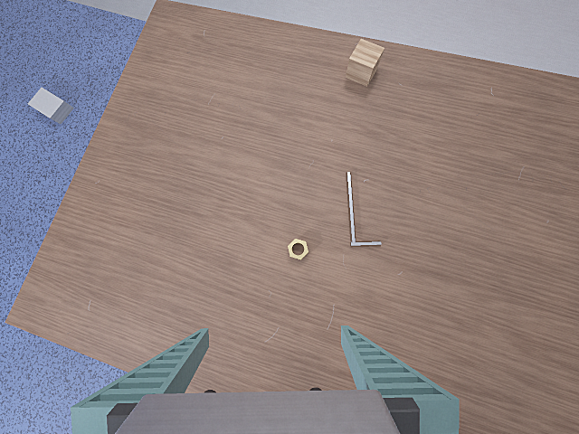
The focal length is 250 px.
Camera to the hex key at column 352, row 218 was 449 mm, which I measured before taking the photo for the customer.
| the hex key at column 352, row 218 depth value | 449 mm |
